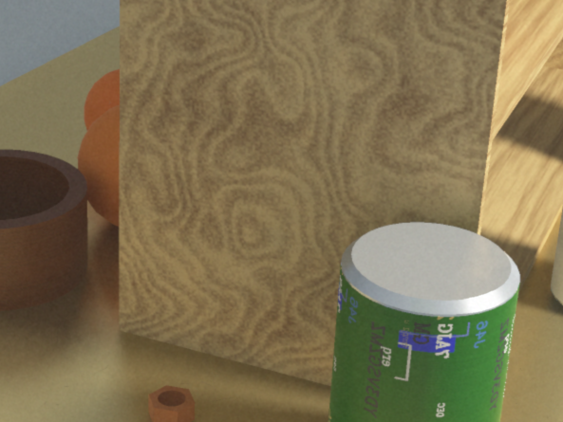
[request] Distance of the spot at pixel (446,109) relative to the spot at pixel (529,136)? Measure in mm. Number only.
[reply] 360
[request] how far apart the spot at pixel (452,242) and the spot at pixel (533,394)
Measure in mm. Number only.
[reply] 134
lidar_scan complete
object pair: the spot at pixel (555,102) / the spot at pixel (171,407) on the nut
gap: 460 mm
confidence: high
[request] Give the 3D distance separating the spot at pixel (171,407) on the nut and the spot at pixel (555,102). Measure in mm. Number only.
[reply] 460
